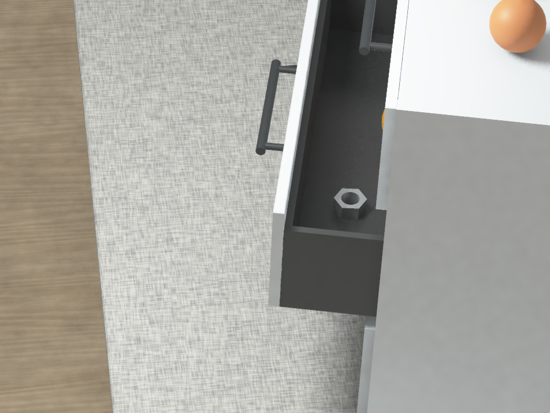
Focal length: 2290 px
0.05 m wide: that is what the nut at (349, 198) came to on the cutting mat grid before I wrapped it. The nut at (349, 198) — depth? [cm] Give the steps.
Physical size = 5.0 cm (given)
Edges: (333, 203), (366, 204)
Apparent size = √((366 − 333)² + (204 − 203)²) = 33 px
Distance from the camera = focal length × physical size / apparent size = 2290 × 5.0 / 33 = 347.0 cm
